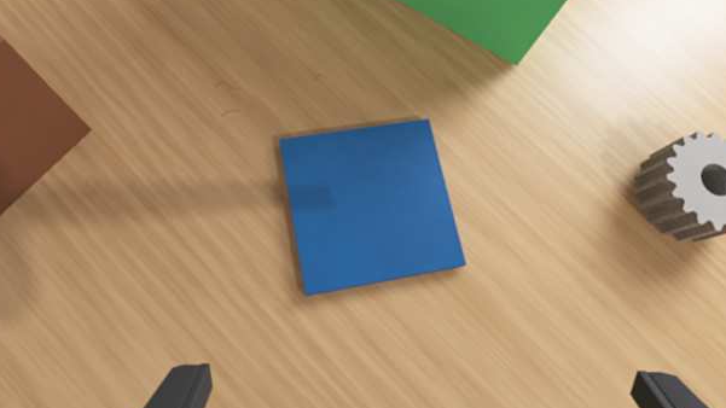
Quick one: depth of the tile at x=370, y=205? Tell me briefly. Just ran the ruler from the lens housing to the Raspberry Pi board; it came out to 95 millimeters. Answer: Along the camera's viewing axis, the tile at x=370, y=205 is 184 millimeters out.
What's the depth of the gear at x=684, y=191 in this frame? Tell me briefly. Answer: The camera sees the gear at x=684, y=191 at a depth of 184 millimeters.
